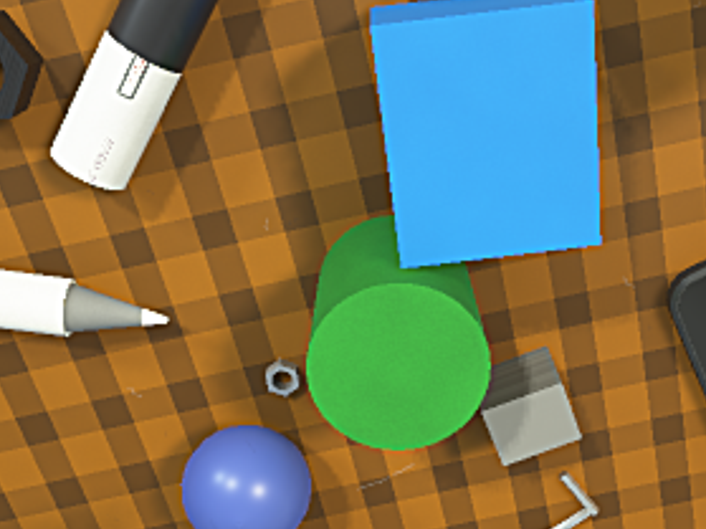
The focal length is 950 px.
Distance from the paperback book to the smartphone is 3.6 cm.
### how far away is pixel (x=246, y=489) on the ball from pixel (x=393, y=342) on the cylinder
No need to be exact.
7 cm.

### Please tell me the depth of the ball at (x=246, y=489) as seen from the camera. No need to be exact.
28 cm.

